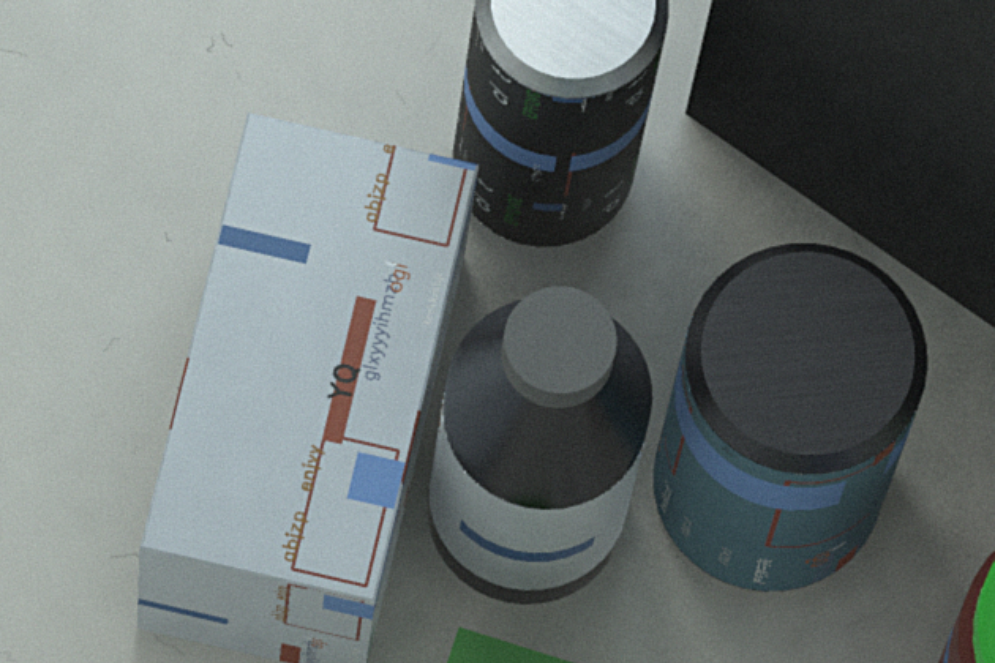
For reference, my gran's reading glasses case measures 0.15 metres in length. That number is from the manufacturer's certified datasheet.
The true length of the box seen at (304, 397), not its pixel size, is 0.15 metres.
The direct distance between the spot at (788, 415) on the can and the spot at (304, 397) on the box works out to 0.14 metres.
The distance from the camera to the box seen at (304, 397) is 2.02 metres.
